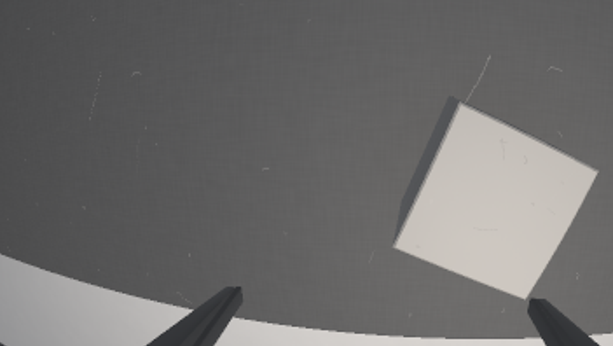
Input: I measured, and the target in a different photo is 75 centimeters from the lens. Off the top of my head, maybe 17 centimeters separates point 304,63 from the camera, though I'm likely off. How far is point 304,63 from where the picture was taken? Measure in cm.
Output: around 16.5 centimeters
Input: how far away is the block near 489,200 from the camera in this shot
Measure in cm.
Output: around 10.7 centimeters
